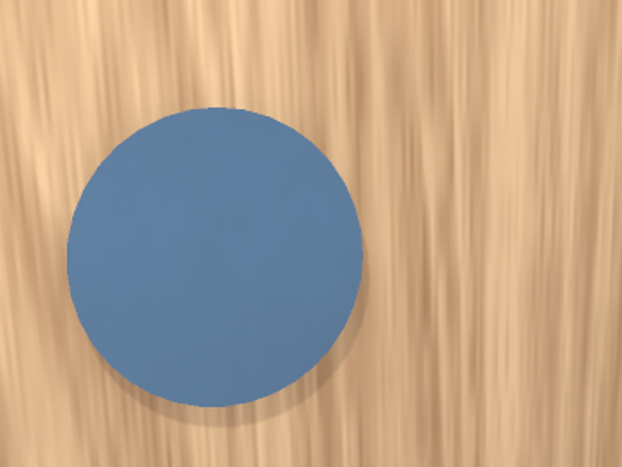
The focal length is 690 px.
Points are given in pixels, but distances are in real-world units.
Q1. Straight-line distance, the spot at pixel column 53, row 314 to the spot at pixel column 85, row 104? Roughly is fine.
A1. Close to 0.07 m.

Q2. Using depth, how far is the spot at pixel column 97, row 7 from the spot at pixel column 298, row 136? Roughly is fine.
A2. Estimated: 0.07 m.

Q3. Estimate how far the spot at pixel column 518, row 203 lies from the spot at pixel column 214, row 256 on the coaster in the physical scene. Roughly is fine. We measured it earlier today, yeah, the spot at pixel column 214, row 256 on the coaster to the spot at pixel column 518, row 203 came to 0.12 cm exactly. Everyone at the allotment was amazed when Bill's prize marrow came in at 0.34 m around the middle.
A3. About 0.12 m, going by the photo. Is 0.12 cm a typo?

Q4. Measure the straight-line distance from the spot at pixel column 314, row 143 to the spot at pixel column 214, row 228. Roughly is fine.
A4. I'd say 0.05 m.

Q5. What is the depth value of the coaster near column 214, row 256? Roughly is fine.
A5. The camera is 0.23 m from the coaster near column 214, row 256.

